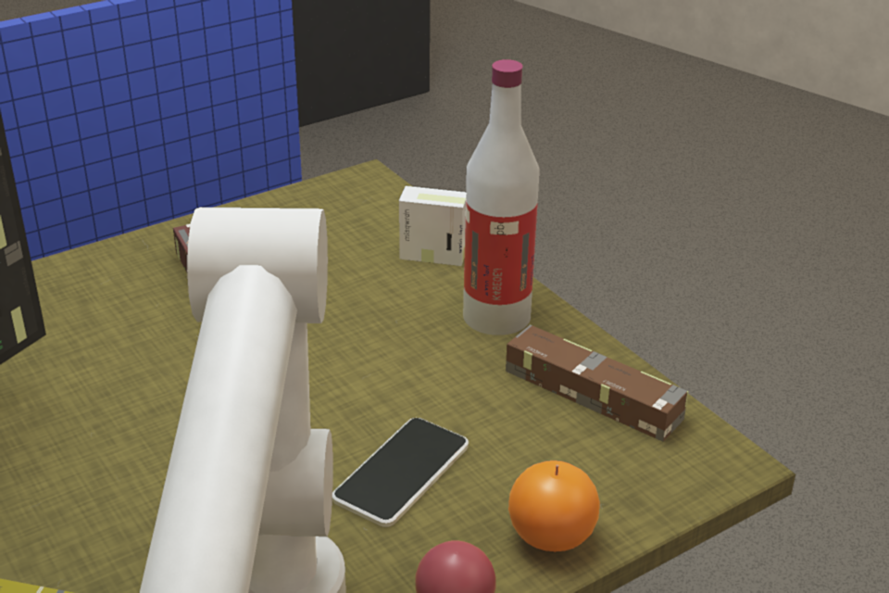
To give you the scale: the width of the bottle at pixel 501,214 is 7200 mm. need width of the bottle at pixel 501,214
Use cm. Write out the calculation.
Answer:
7200 mm can't be right, so I'll go by the picture.
Depth: about 130.3 cm
Edge pixels: (466, 195), (537, 199)
Apparent size = sqrt((537 - 466)^2 + (199 - 195)^2) = 71 px
Focal length: about 1250 px
Real size = depth * apparent size / focal length = 130.3 * 71 / 1250 = 7.4 cm
